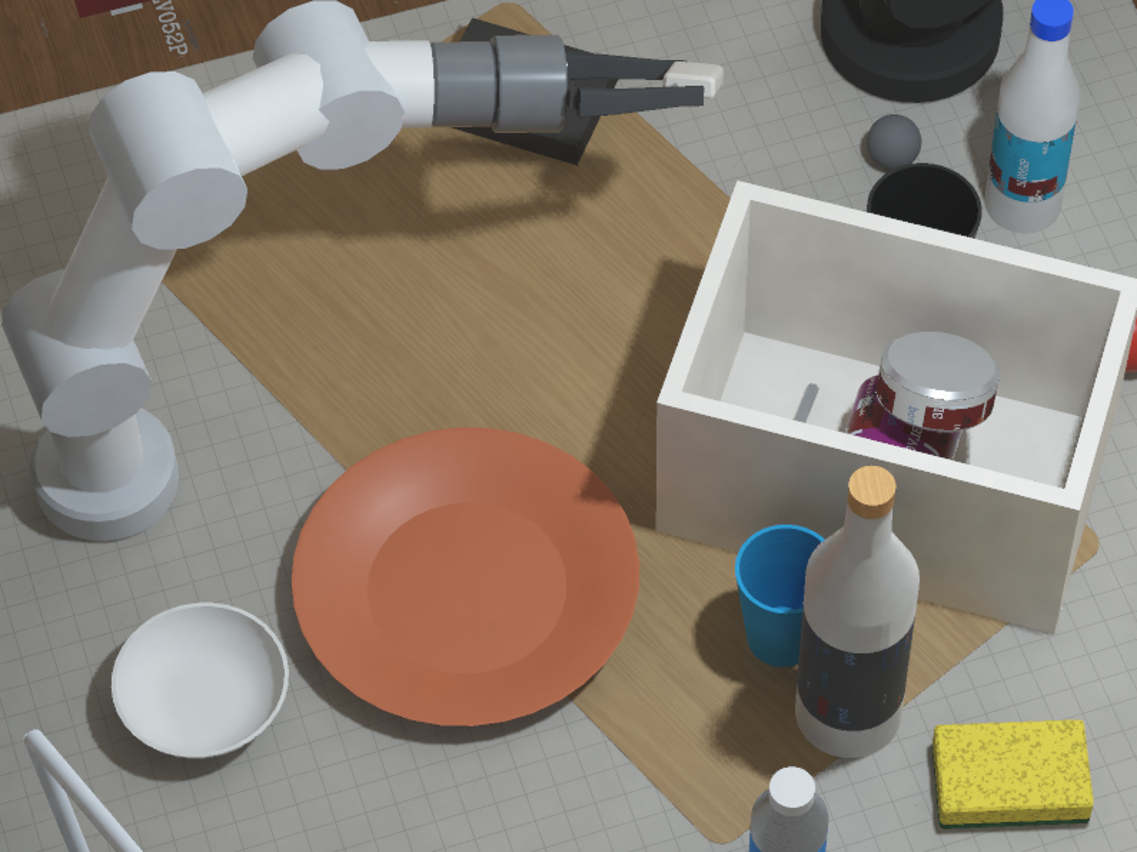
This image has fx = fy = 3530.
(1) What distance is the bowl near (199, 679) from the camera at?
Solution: 2.51 meters
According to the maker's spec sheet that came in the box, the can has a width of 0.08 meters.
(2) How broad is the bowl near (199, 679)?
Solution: 0.12 meters
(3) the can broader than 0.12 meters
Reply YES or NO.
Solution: NO
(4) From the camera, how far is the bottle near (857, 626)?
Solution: 2.22 meters
